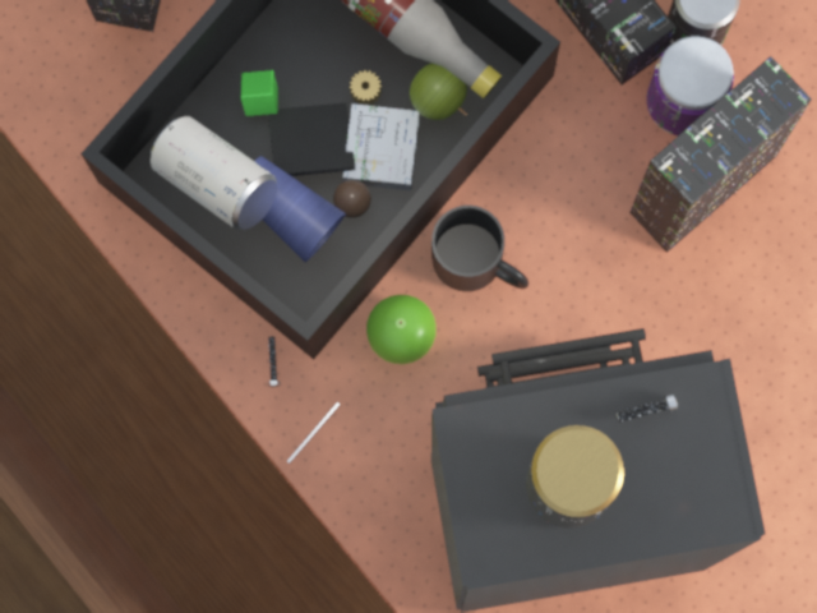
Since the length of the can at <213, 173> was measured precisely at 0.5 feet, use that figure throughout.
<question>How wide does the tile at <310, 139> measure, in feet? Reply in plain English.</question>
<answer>The tile at <310, 139> measures 0.3 feet across.</answer>
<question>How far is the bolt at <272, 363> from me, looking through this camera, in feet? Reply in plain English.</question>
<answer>Seen from the camera, the bolt at <272, 363> lies at a depth of 8.5 feet.</answer>
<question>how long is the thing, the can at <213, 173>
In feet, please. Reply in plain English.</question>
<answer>The span of the can at <213, 173> along its longest direction is 0.5 feet.</answer>
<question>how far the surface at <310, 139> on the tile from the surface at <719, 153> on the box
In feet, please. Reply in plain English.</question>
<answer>A straight line from the surface at <310, 139> on the tile to the surface at <719, 153> on the box would be 1.7 feet long.</answer>
